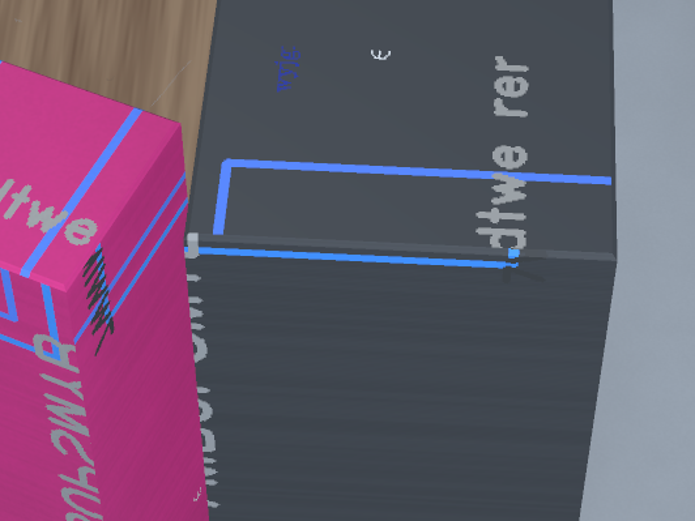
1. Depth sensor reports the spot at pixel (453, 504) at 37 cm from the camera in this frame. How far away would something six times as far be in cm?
222 cm
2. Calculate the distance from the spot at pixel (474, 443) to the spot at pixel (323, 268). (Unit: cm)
4.9 cm
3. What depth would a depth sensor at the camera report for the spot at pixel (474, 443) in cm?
35.5 cm
